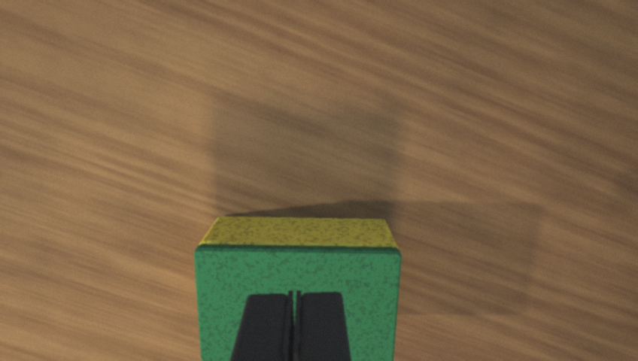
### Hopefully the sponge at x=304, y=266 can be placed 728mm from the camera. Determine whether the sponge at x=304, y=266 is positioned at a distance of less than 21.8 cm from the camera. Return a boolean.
True

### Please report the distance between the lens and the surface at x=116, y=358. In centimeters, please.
22.6 cm

